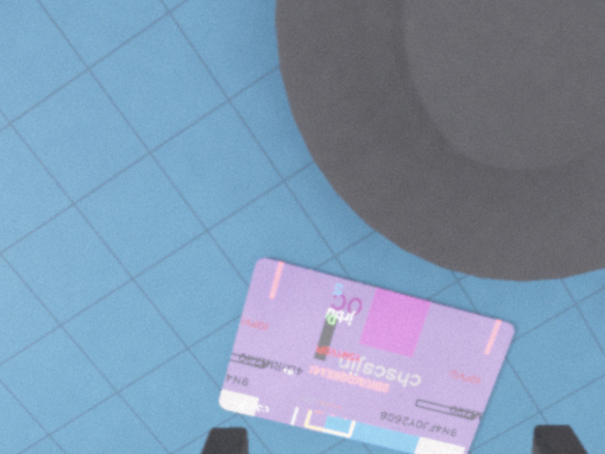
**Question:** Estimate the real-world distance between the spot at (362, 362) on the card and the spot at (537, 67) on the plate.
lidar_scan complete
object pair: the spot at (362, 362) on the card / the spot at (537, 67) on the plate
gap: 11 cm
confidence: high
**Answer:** 11 cm

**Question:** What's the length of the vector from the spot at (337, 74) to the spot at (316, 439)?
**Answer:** roughly 13 cm

